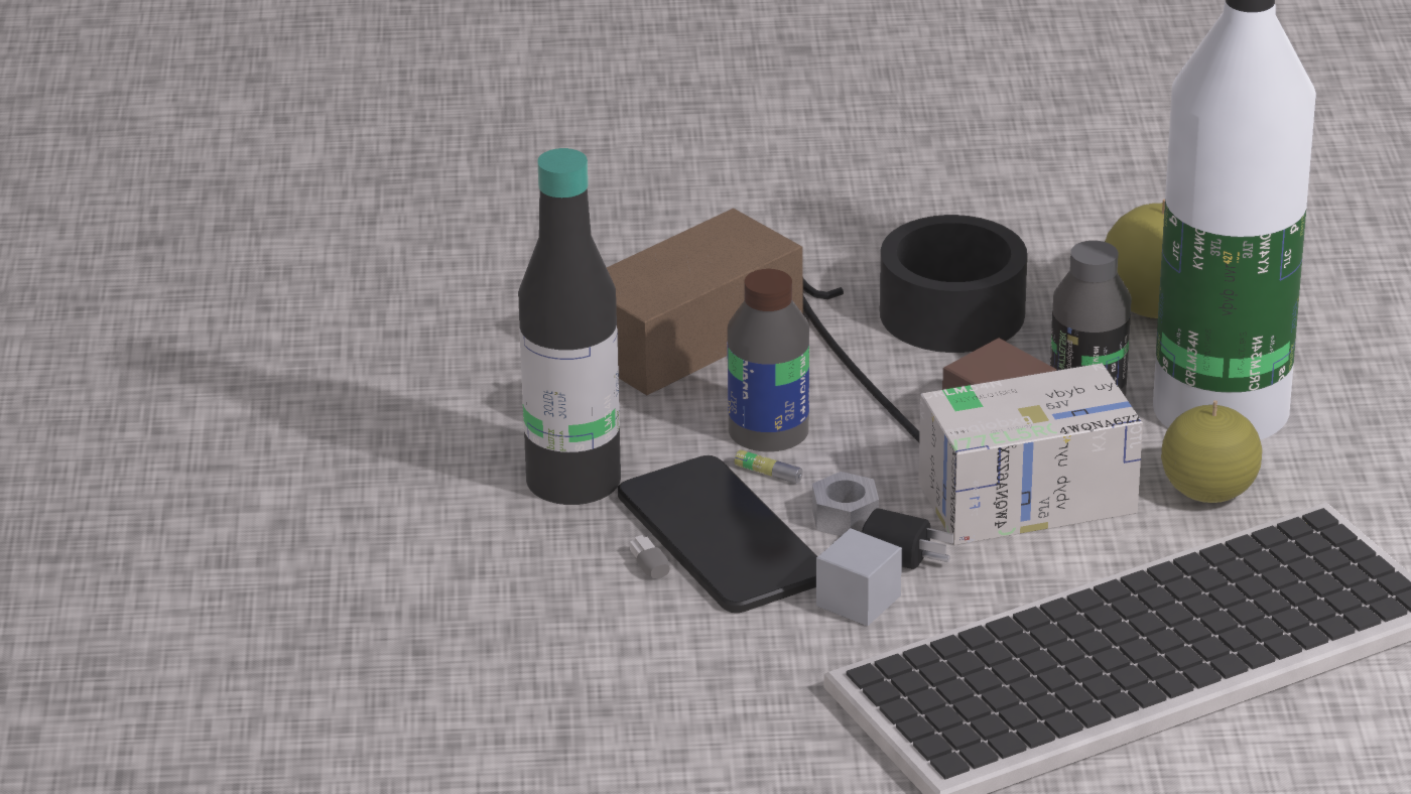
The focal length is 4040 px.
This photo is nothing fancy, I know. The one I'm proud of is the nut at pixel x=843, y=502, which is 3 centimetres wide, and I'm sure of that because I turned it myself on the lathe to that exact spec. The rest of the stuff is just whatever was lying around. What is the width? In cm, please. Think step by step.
Real size = 3.0 cm (from the question)
No estimate is needed, so the answer is 3.0 cm.
